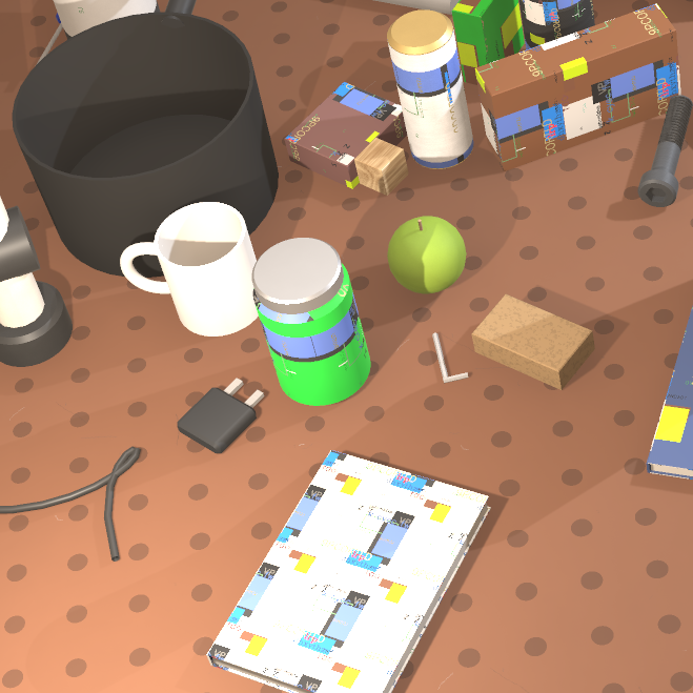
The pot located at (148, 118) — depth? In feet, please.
6 feet.
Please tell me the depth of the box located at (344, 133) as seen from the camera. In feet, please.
5.7 feet.
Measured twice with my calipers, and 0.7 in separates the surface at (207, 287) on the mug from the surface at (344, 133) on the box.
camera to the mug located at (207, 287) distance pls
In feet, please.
5.2 feet.
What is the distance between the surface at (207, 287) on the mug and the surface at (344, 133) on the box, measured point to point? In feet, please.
I think there's been a mix-up: it looks like 0.7 feet, not 0.7 in.
